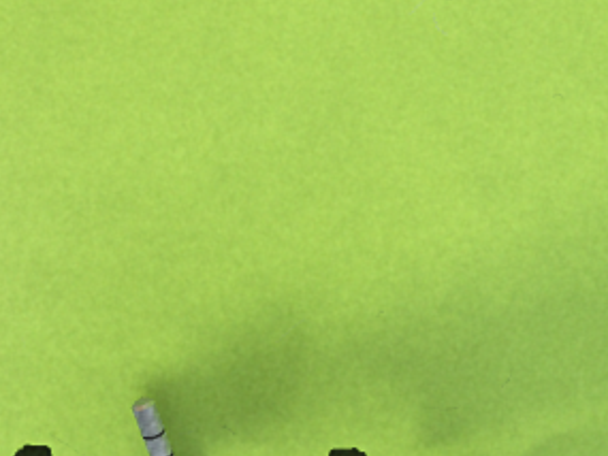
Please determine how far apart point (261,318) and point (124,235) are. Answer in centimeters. 4 cm
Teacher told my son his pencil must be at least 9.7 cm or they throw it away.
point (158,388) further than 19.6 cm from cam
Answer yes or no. no
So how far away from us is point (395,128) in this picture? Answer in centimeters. 13.9 cm
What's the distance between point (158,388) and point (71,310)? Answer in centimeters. 3.1 cm
